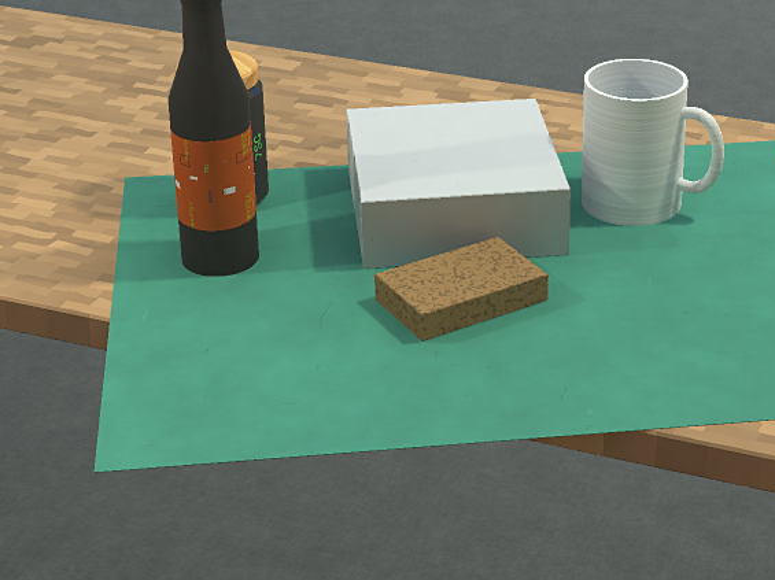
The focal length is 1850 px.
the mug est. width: 0.11 metres.
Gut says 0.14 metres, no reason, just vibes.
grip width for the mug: 0.11 metres.
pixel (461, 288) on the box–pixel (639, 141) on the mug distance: 0.2 metres.
